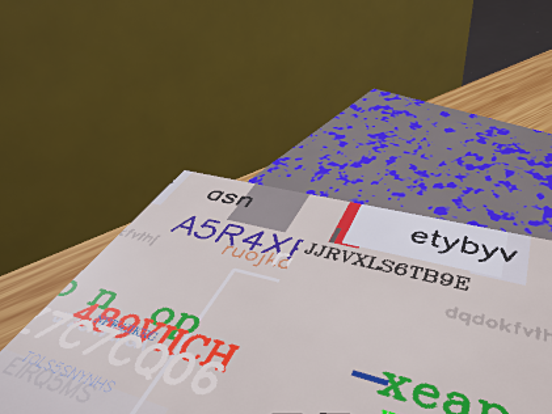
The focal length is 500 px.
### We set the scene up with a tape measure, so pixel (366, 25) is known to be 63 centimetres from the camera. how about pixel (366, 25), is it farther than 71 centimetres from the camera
no

